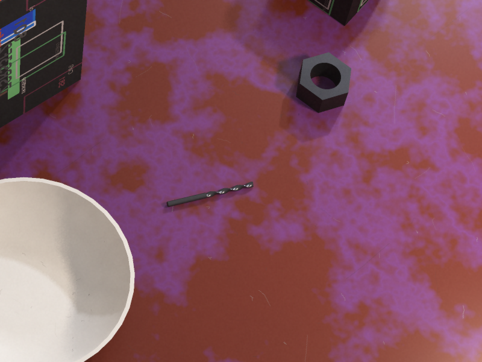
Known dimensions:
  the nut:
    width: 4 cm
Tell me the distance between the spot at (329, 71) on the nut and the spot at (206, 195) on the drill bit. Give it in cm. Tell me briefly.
15 cm
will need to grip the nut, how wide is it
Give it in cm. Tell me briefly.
4 cm wide.
